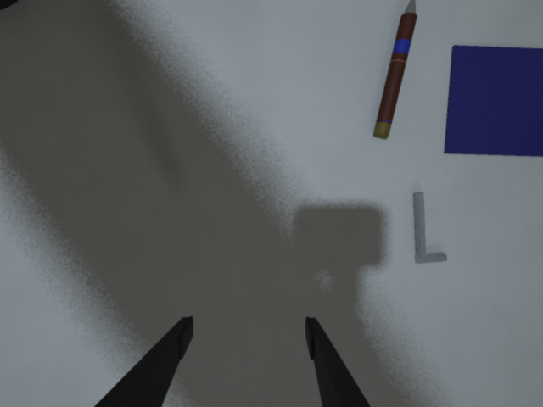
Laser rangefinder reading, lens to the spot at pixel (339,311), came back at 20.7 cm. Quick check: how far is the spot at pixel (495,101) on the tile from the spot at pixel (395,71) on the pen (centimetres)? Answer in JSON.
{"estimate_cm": 7.5}
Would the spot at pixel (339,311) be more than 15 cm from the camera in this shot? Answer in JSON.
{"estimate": true}
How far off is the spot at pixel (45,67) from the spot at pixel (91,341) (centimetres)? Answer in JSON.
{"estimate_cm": 19.1}
